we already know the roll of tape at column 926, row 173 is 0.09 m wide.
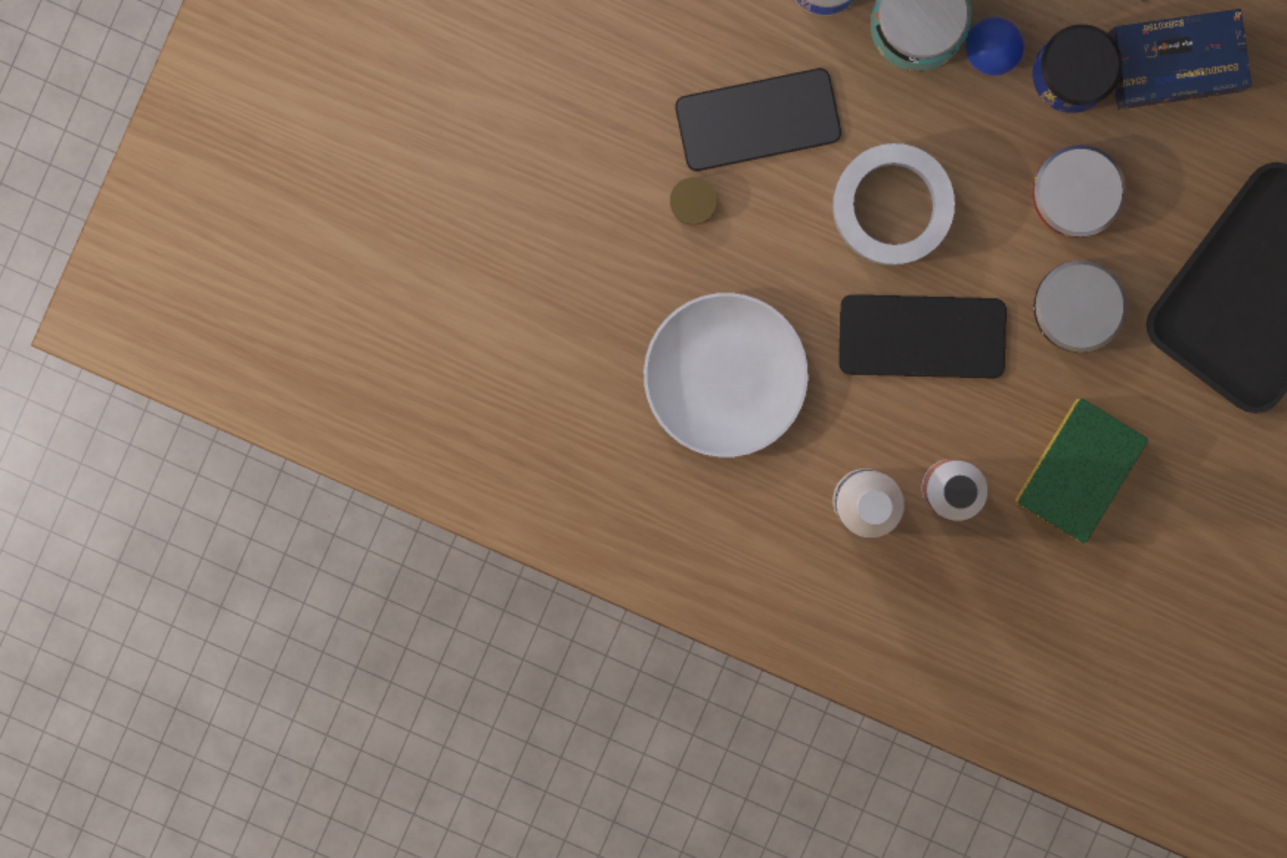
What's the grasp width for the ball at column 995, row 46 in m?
roughly 0.04 m
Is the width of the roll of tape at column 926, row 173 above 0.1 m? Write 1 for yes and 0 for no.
0
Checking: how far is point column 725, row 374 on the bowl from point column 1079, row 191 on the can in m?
roughly 0.3 m
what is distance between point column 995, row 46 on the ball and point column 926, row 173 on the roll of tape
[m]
roughly 0.11 m
